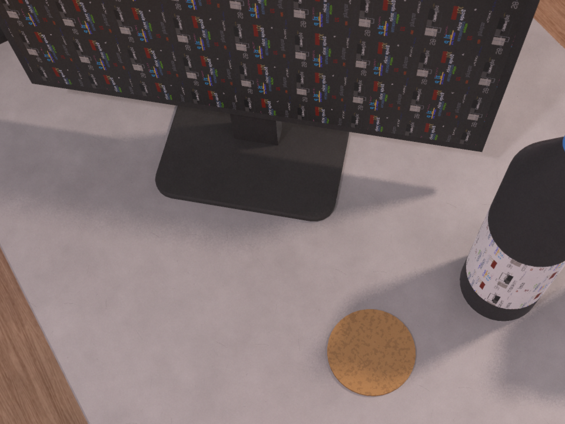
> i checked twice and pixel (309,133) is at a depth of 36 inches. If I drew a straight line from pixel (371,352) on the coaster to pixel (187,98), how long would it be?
13.5 inches
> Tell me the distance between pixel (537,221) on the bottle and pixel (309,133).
14.5 inches
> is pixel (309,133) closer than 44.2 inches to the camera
Yes
